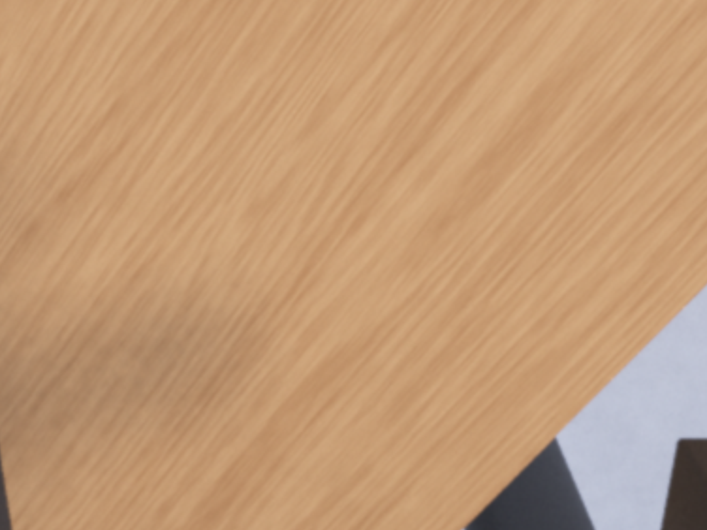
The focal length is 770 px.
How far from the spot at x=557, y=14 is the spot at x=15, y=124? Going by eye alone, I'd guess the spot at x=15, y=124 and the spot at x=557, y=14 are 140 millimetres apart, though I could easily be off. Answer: approximately 190 millimetres
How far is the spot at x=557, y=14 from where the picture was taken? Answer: approximately 253 millimetres
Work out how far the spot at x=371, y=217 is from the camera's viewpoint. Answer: approximately 281 millimetres
